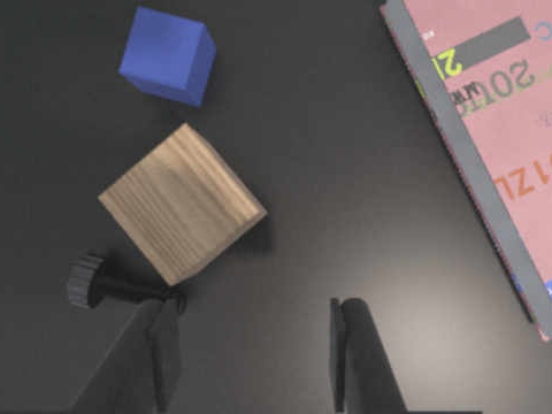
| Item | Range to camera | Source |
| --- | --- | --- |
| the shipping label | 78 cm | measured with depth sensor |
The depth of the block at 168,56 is 18.5 cm.
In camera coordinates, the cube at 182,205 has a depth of 16.7 cm.
